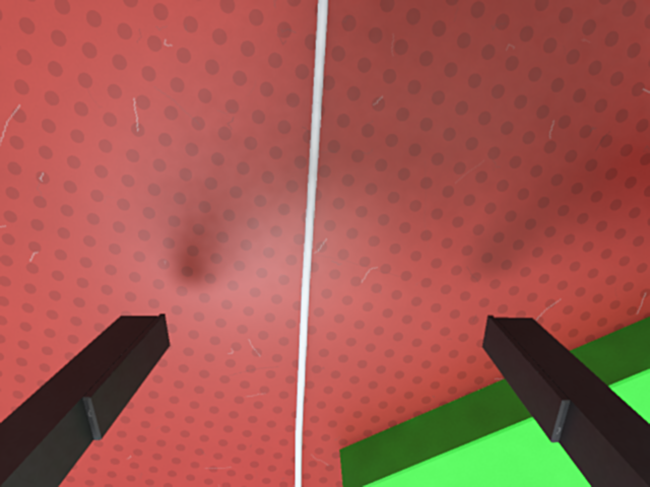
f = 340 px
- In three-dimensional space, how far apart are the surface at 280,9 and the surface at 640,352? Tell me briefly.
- 18.9 centimeters or so.
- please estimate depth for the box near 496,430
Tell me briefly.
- I'd say 14.1 centimeters.
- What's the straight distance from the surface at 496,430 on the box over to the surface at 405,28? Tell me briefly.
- About 15.7 centimeters, straight-line.
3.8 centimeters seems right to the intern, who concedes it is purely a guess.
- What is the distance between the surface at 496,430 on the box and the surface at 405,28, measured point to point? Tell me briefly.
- The distance is about 15.7 centimeters.
